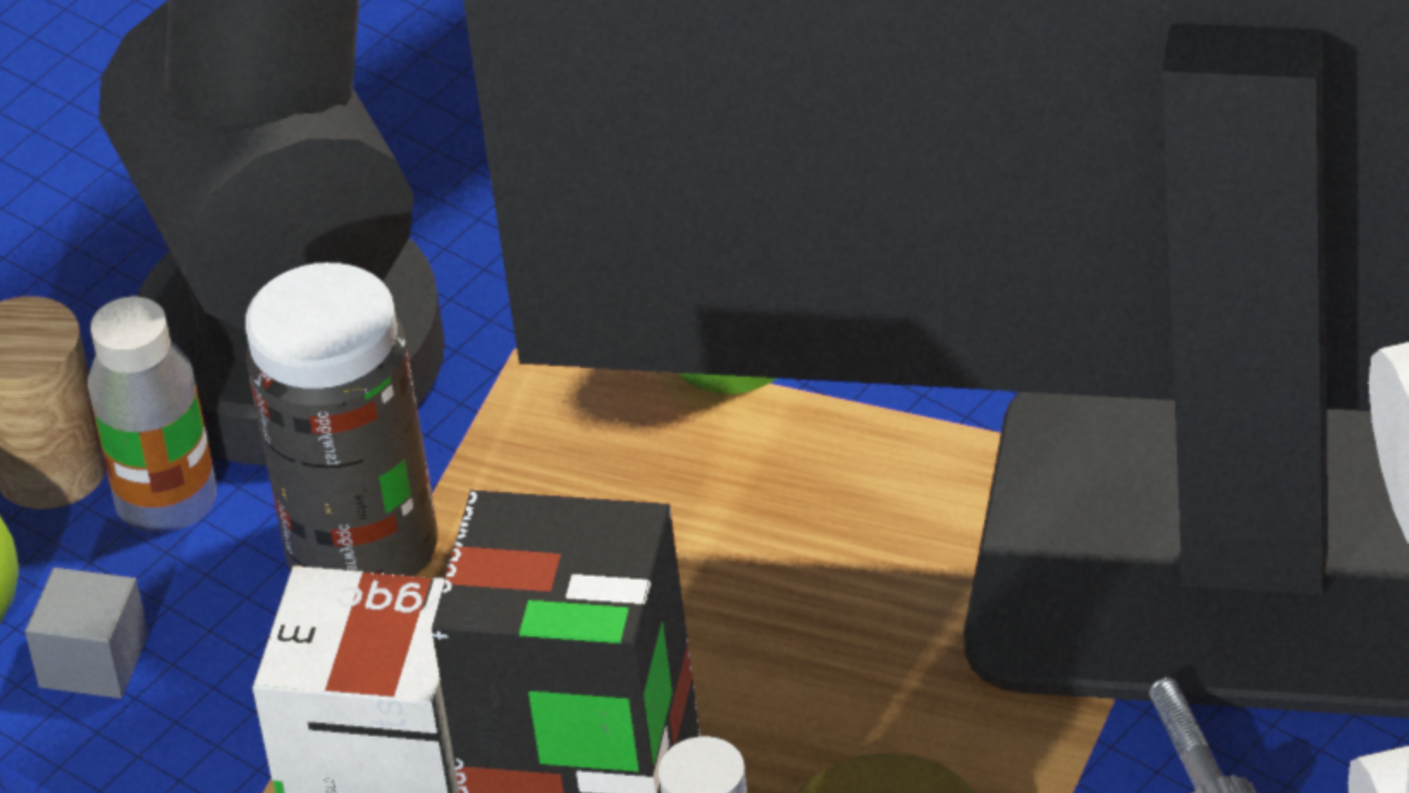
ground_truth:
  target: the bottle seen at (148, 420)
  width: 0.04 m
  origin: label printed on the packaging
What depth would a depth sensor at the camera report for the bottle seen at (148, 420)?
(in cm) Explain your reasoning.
Real span ≈ 4.0 cm, as given
Opposite edges: (96, 426), (199, 403)
Span in pixels = √((199 - 96)² + (426 - 403)²) = 106 px
Focal length ≈ 5970 px
Depth = focal length × real span / span in pixels = 5970 × 4.0 / 106 = 225.3 cm
